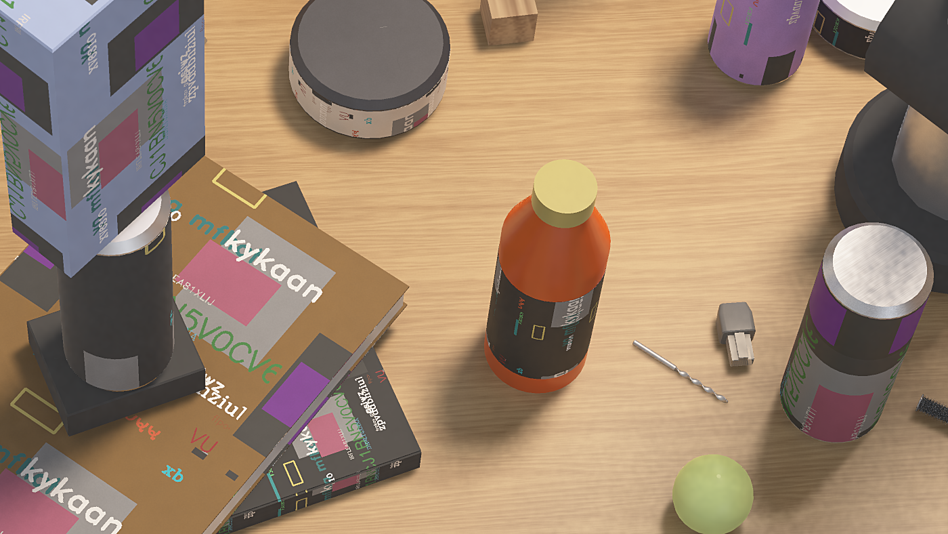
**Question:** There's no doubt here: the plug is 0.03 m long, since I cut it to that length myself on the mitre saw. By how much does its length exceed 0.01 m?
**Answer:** 0.02 m

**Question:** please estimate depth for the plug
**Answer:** 1.36 m

